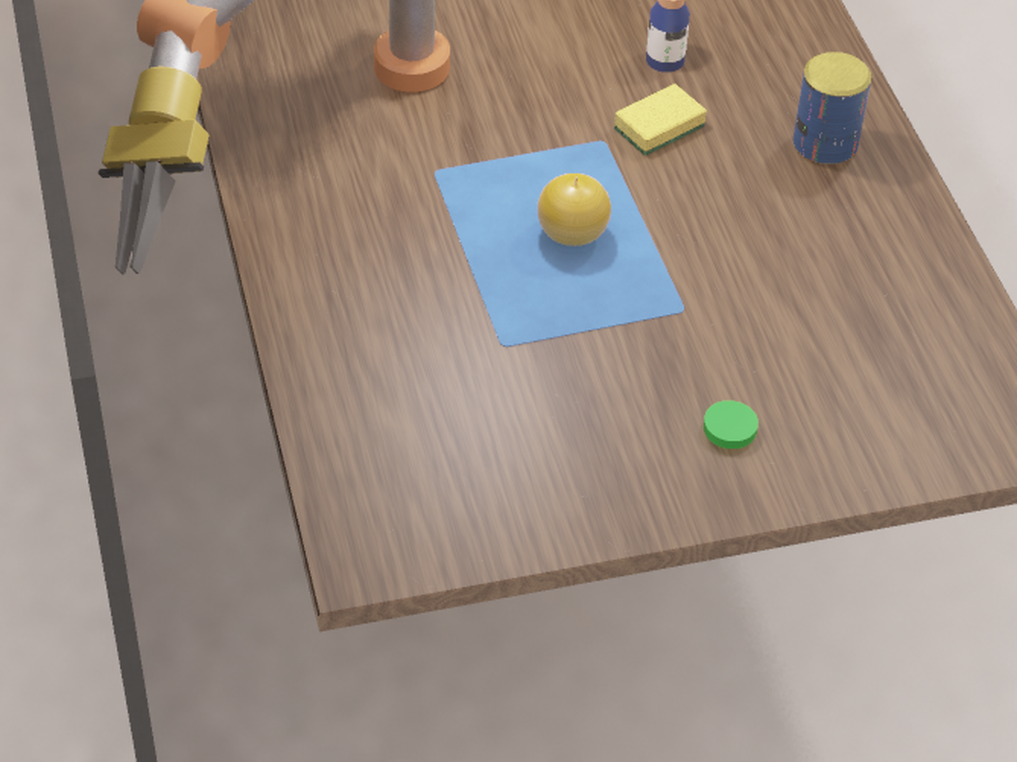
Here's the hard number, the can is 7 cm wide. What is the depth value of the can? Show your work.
Actual size = 7.0 cm (as stated)
Edge pixels: (798, 101), (864, 114)
Apparent size = sqrt((864 - 798)^2 + (114 - 101)^2) = 67 px
Focal length: about 2210 px
Depth = focal length * actual size / apparent size = 2210 * 7.0 / 67 = 230.9 cm
